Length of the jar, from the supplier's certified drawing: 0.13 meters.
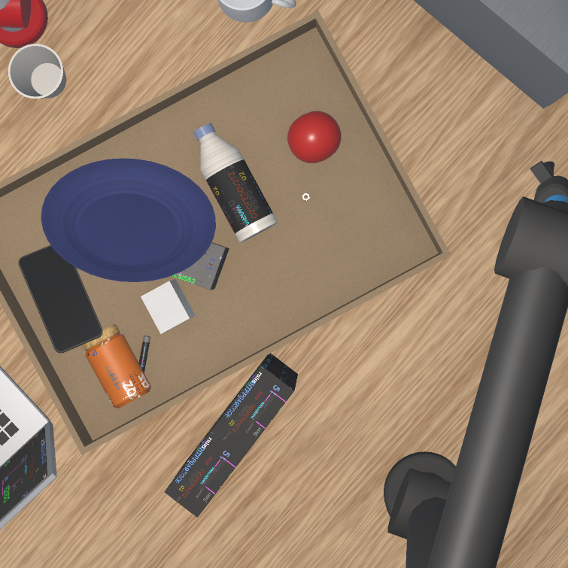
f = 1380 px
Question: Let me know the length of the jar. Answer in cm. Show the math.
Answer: True size ~ 13.0 cm (from the question)
There's nothing to calculate: the length is 13.0 cm.
